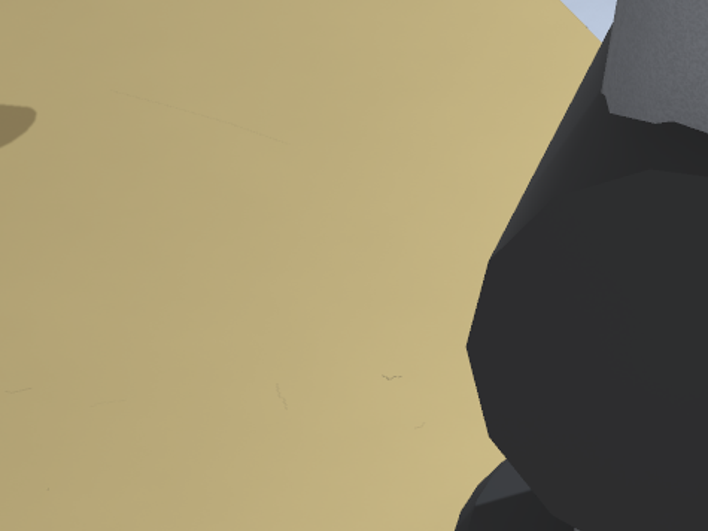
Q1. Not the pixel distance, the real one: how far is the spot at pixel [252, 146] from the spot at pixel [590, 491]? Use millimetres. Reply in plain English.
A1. In the real scene, the spot at pixel [252, 146] and the spot at pixel [590, 491] are separated by 320 millimetres, point to point.

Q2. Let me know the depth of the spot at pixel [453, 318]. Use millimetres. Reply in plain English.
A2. The spot at pixel [453, 318] has a depth from the camera of 1298 millimetres.

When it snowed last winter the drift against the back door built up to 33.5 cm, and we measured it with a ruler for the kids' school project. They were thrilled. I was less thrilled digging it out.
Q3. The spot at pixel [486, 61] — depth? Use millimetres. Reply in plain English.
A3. The spot at pixel [486, 61] sits 1420 millimetres from the camera.

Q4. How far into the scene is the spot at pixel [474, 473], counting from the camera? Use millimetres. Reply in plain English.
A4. Measured from the camera, the spot at pixel [474, 473] is 1234 millimetres away.

